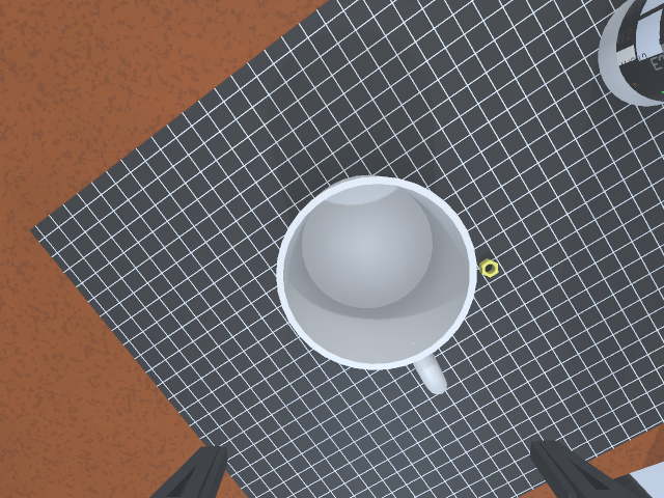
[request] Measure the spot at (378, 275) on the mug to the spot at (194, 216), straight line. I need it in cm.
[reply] 12.1
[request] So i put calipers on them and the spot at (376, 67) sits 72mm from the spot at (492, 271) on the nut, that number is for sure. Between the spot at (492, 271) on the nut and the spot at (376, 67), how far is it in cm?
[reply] 7.2
